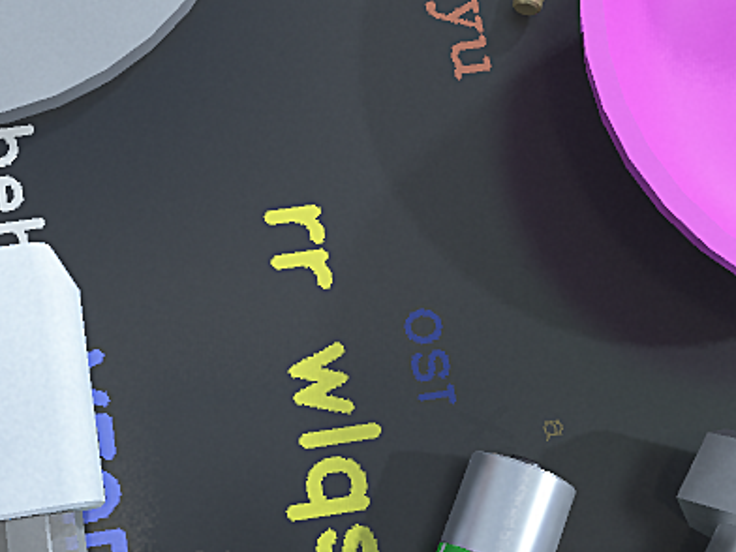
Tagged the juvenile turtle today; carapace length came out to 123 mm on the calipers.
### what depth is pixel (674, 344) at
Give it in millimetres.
158

